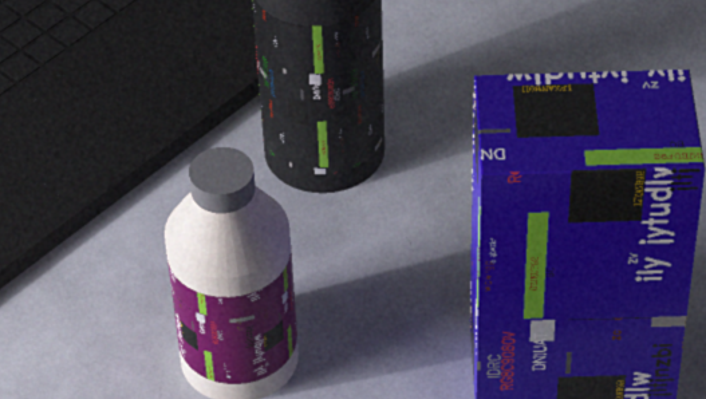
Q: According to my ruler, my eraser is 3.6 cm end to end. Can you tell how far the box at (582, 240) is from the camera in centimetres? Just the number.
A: 105.1
